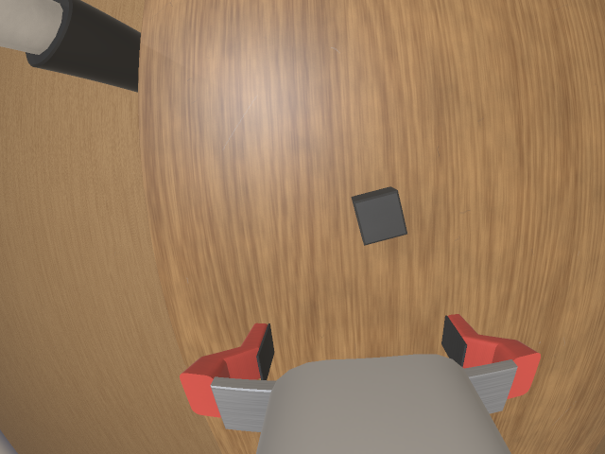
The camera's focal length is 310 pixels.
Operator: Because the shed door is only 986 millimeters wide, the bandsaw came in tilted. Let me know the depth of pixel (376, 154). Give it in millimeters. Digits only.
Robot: 223
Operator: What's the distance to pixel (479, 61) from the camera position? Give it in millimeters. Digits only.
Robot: 195
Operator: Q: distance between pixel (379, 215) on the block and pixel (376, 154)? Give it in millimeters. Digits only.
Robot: 52
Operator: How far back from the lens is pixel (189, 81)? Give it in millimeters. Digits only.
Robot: 226
